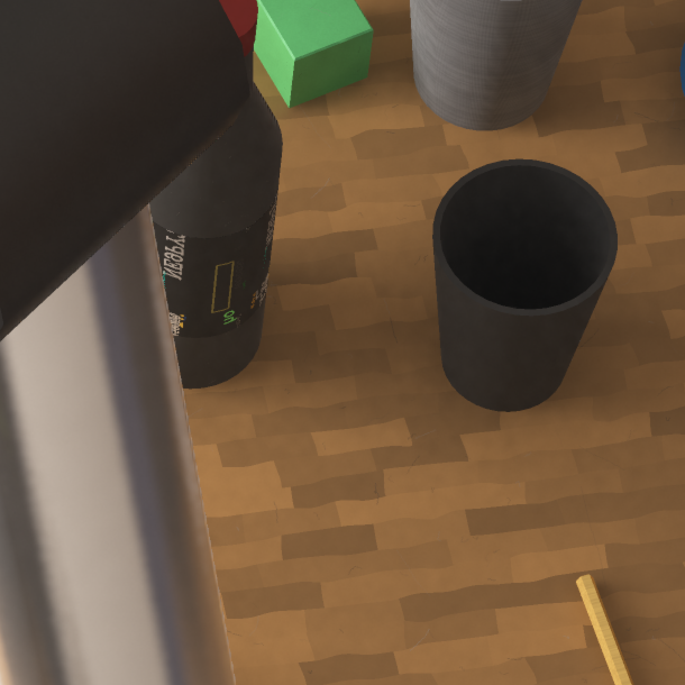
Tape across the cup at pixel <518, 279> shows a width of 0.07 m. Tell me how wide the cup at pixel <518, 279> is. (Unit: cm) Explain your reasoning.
Actual size = 7.0 cm (your figure)
No estimate is needed, so the answer is 7.0 cm.
